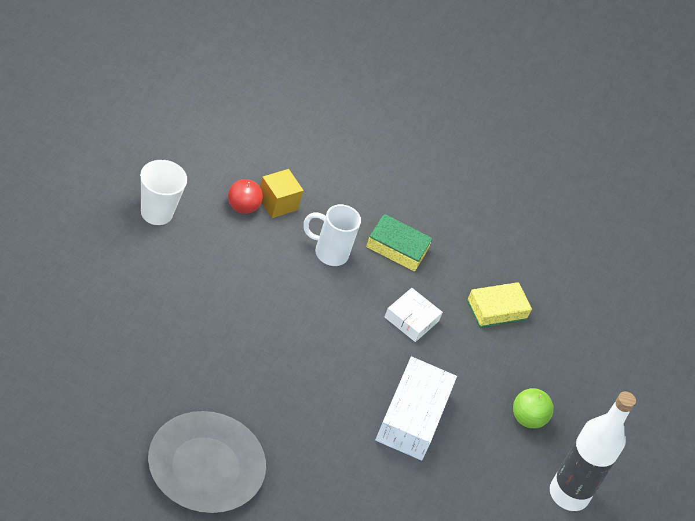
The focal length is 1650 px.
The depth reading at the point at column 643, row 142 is 11.8 feet.
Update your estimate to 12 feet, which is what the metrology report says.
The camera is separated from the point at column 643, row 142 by 12 feet.
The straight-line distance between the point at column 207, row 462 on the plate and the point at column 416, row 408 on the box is 1.3 feet.
